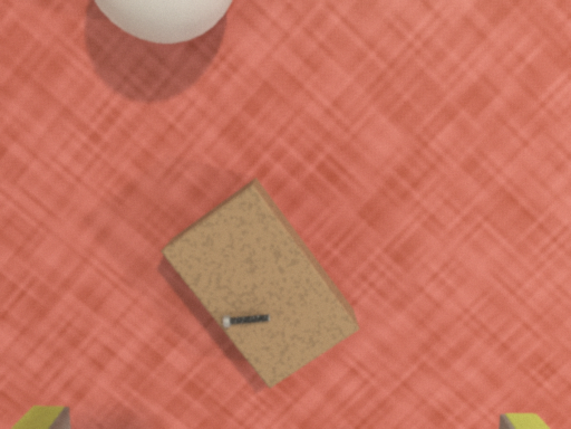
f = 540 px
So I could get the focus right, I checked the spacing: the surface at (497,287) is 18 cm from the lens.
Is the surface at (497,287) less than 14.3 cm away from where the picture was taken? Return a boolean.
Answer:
False
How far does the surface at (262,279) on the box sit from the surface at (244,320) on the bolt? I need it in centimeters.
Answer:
1.3 cm
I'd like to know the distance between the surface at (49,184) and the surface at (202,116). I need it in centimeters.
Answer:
5.5 cm
